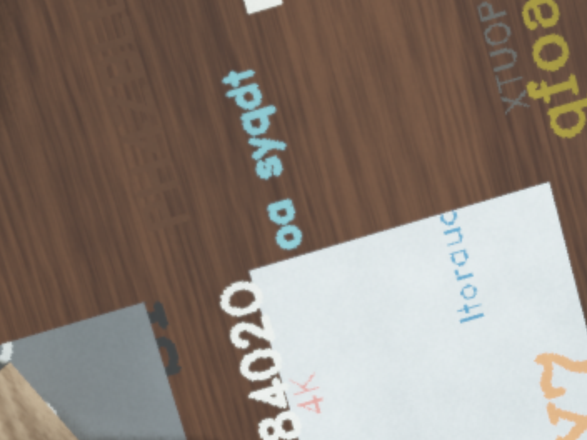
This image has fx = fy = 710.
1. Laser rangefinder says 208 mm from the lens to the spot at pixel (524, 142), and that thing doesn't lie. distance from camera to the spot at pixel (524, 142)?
208 mm
